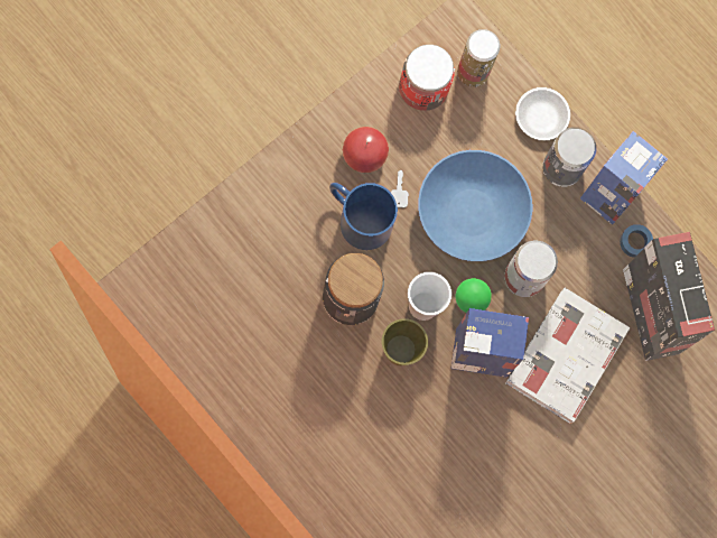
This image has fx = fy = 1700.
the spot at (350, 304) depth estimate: 2.55 m
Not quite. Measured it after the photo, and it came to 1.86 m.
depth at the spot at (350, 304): 1.86 m
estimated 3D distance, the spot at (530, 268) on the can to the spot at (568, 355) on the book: 0.12 m
